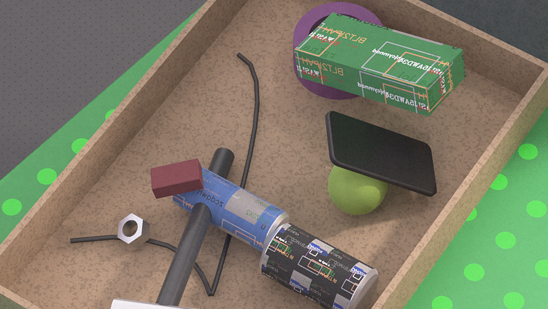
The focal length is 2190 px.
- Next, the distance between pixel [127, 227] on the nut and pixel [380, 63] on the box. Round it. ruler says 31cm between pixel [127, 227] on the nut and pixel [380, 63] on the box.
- 31cm
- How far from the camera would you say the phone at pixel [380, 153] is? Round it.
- 224cm
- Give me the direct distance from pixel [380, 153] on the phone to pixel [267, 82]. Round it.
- 19cm
